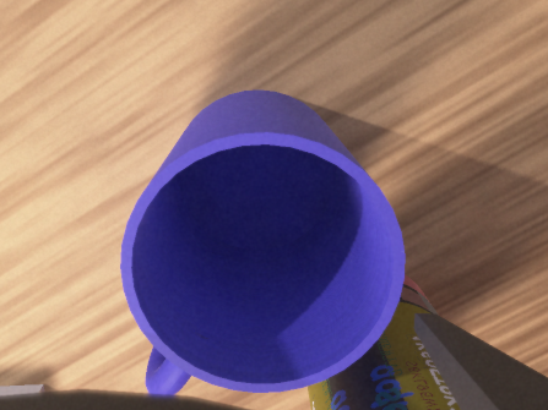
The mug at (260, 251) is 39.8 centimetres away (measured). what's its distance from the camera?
You said it's 39.8 centimetres.
